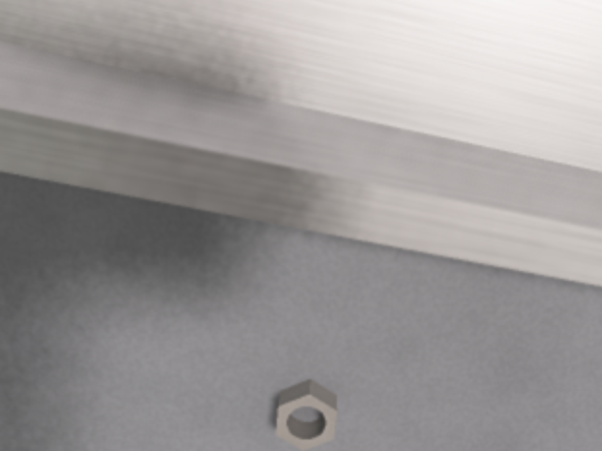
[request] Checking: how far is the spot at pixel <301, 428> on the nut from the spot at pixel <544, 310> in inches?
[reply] From the spot at pixel <301, 428> on the nut to the spot at pixel <544, 310> it is 1.8 inches.
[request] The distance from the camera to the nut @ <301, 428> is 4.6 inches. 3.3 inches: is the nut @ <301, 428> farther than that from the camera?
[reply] Yes.
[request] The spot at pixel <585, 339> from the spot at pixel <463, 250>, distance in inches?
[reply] The segment joining the spot at pixel <585, 339> and the spot at pixel <463, 250> has a length of 2.2 inches.
